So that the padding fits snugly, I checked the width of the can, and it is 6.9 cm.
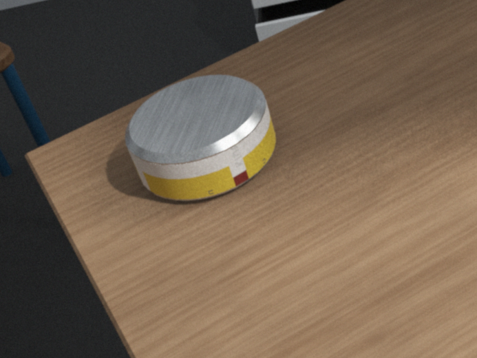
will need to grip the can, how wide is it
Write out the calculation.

Actual size = 6.9 cm (from the question)
Answer: 6.9 cm
